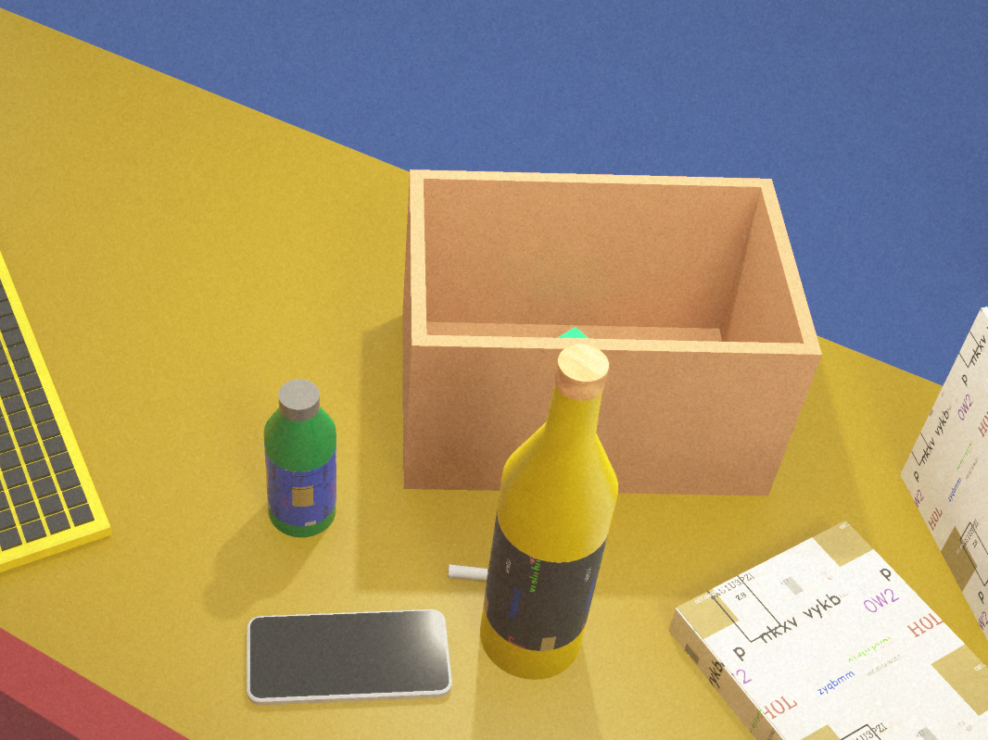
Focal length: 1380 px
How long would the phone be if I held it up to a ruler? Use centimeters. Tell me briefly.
Somewhere around 14.7 cm.
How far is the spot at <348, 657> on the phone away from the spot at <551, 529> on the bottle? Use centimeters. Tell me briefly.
Estimated: 21.8 cm.
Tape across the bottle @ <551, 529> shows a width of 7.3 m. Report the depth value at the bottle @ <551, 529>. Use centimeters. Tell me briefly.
I'd estimate 87.8 cm.
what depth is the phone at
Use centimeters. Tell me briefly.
It's about 101.1 cm away.
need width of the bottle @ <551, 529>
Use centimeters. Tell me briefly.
That 7.3 m doesn't fit this picture. I'd estimate 7.3 cm.
